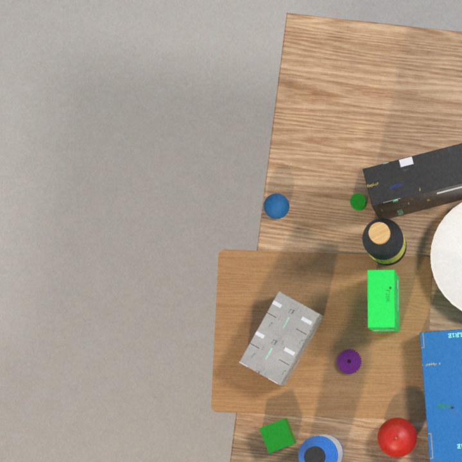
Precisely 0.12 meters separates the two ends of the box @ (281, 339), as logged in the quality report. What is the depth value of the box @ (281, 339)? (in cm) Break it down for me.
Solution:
True size = 12.0 cm (as stated)
Endpoints: (261, 374), (301, 303)
Size in pixels = sqrt((301 - 261)^2 + (374 - 303)^2) = 81 px
Focal length ≈ 1770 px
Depth = focal length * true size / size in pixels = 1770 * 12.0 / 81 = 262.2 cm
